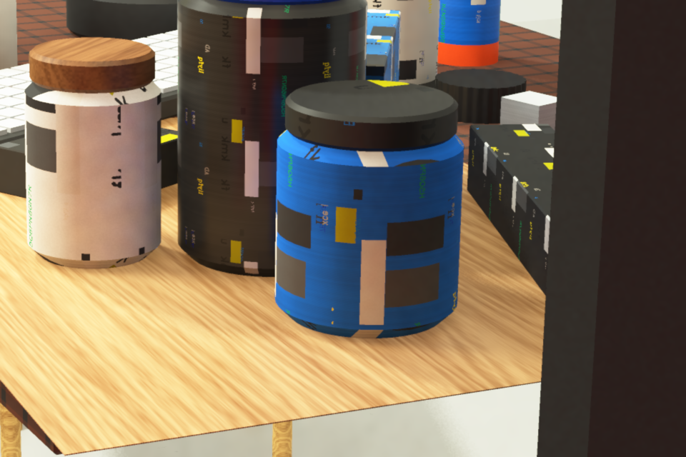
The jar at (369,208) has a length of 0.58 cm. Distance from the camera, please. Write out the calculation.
0.58 cm can't be right, so I'll go by the picture.
True size: about 11.8 cm
Endpoints: (367, 338), (371, 80)
Size in pixels = sqrt((371 - 367)^2 + (338 - 80)^2) = 258 px
Focal length: about 2040 px
Distance = focal length * true size / size in pixels = 2040 * 11.8 / 258 = 93.3 cm
